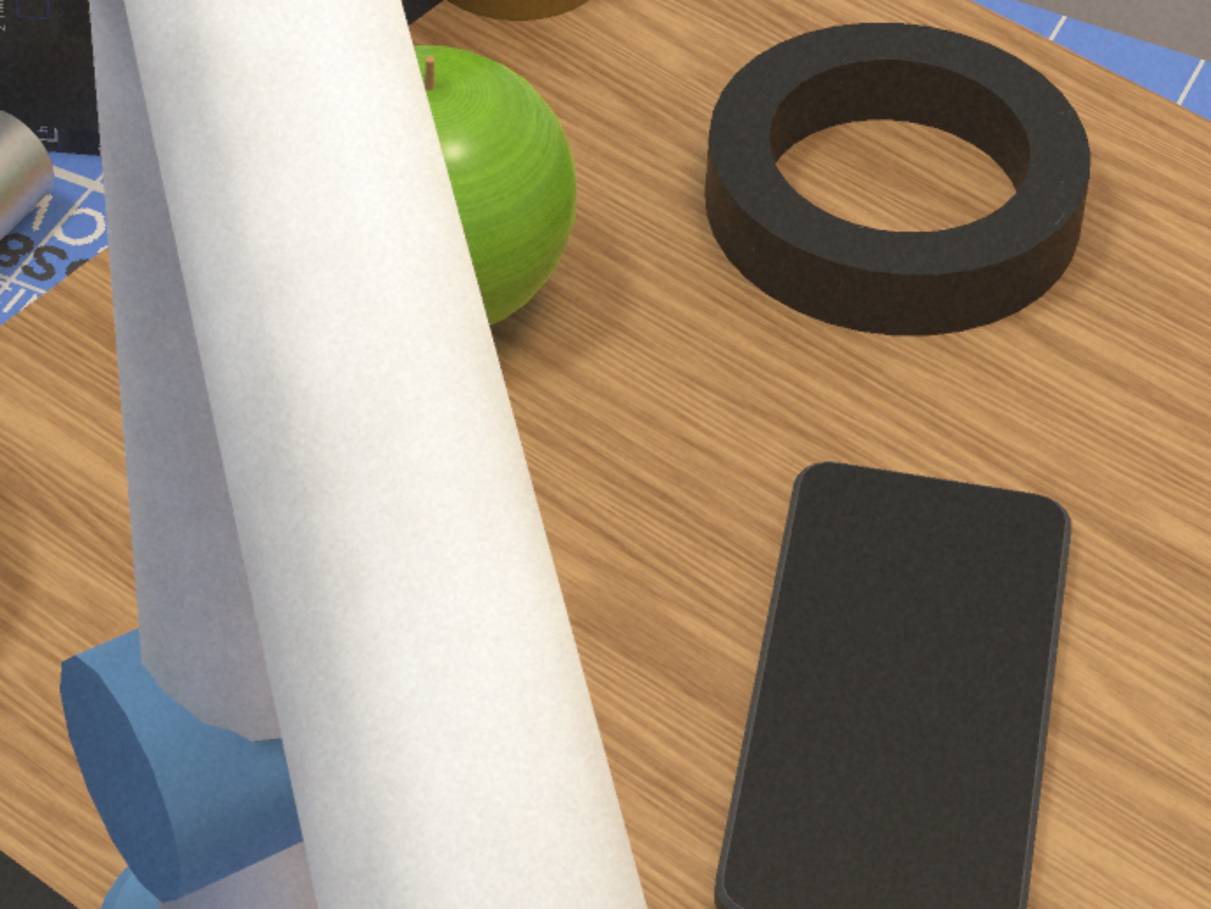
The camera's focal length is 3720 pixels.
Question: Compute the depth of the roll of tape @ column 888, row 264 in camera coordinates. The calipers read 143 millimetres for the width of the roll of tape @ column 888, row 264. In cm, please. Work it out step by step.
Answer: Physical size = 14.3 cm (given)
Endpoints: (708, 160), (1085, 198)
Apparent size = √((1085 - 708)² + (198 - 160)²) = 379 px
Depth = focal length × physical size / apparent size = 3720 × 14.3 / 379 = 140.4 cm
